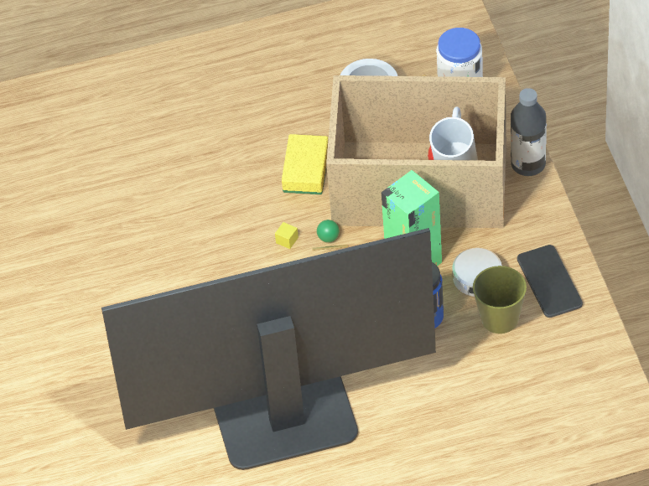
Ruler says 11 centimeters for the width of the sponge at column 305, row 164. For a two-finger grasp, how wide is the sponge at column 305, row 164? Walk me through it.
True size: about 11.0 cm, as given
No estimate is needed, so the answer is 11.0 cm.
